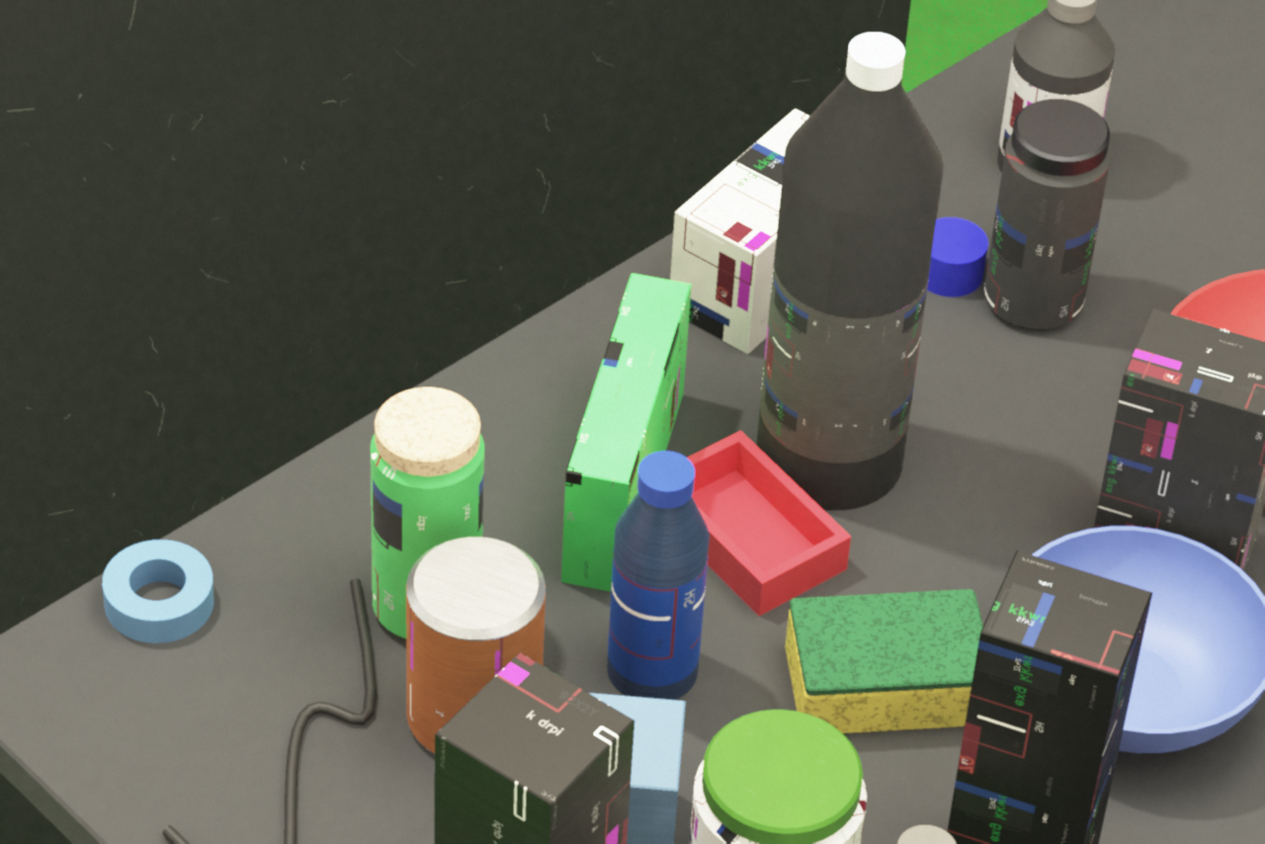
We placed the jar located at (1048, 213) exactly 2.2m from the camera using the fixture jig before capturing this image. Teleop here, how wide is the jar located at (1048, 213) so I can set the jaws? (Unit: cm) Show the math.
Distance: about 220.0 cm (your figure)
Edges: (997, 205), (1098, 223)
Size in the image = sqrt((1098 - 997)^2 + (223 - 205)^2) = 103 px
Focal length: about 3600 px
Actual size = distance * size in the image / focal length = 220.0 * 103 / 3600 = 6.3 cm
